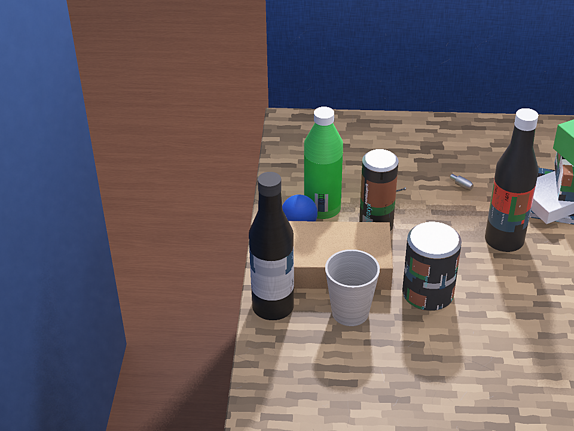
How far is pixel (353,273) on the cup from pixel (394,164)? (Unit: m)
0.18m
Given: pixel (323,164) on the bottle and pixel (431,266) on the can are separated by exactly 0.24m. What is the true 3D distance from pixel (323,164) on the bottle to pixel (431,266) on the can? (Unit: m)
0.24m
